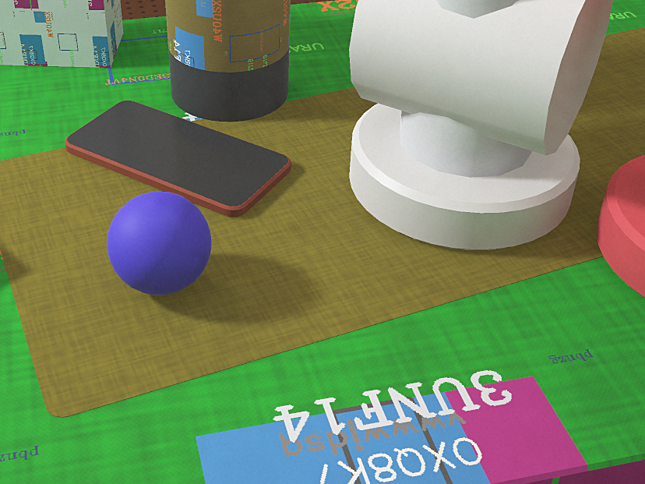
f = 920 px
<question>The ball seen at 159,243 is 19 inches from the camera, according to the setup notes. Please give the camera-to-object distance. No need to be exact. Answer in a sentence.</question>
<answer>The stated value is 19 inches.</answer>
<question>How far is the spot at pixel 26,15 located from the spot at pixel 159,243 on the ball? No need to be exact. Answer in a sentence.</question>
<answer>It comes to 12 inches.</answer>
